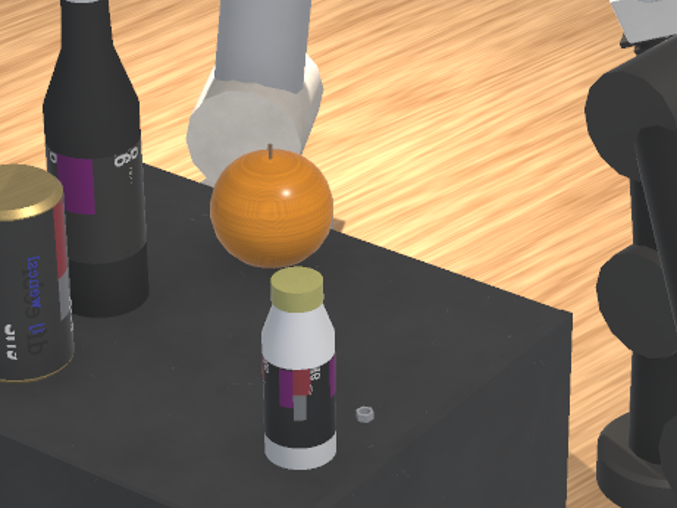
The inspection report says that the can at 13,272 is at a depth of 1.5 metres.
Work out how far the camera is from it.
1.5 metres
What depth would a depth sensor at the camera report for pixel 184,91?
2.3 metres
